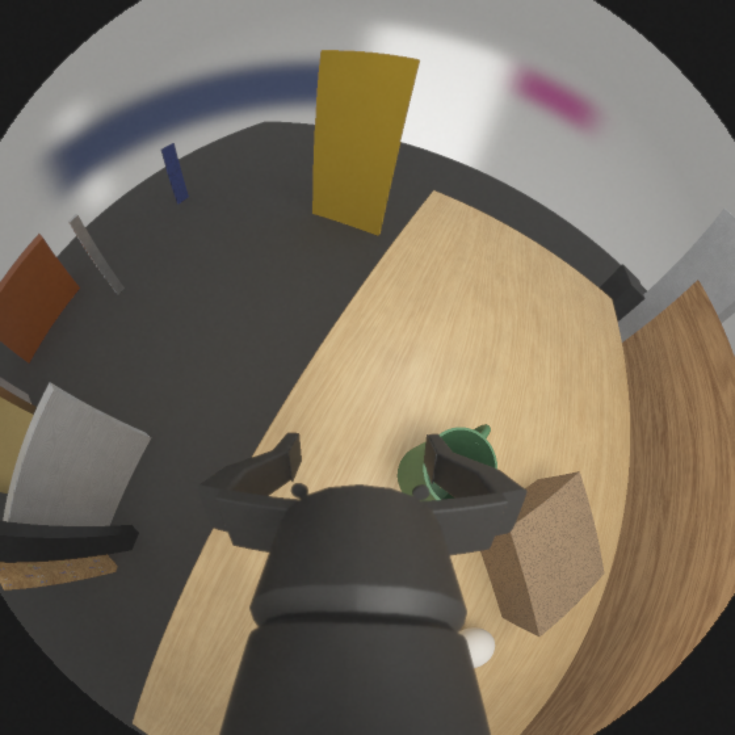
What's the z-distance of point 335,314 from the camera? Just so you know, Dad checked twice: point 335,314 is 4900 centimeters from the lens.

About 149.3 centimeters, going by the photo. Is 4900 centimeters a typo?

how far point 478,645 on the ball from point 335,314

roughly 149.6 centimeters

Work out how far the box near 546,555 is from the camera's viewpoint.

roughly 21.4 centimeters

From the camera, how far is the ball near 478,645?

roughly 18.3 centimeters

